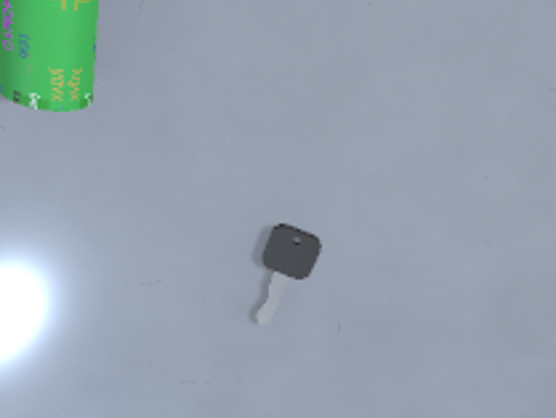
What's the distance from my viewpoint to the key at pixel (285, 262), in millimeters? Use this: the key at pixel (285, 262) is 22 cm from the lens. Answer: 220 millimeters
